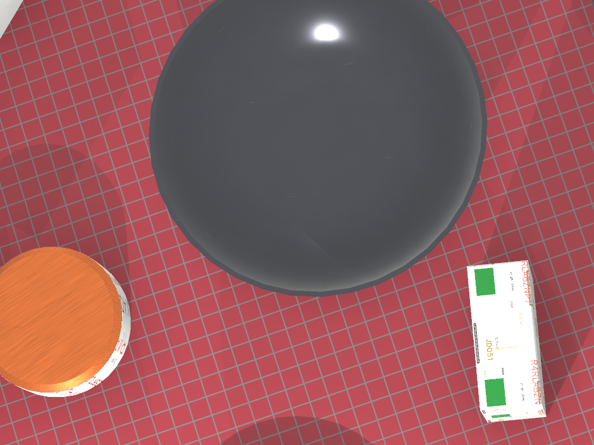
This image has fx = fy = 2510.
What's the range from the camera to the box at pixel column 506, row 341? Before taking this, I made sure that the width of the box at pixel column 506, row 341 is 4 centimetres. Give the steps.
True span = 4.0 cm (as stated)
Opposite edges: (473, 344), (538, 338)
Span in pixels = √((538 - 473)² + (344 - 338)²) = 65 px
Distance from the camera = focal length × true span / span in pixels = 2510 × 4.0 / 65 = 154.5 cm
